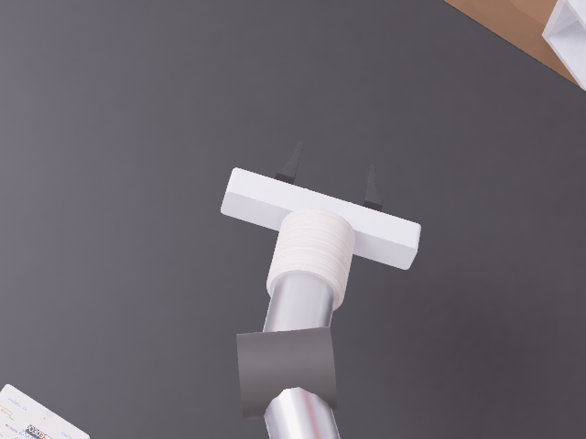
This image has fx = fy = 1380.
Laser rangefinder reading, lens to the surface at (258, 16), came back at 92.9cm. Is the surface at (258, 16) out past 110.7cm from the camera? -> No.
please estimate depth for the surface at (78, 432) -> Roughly 85.6cm.
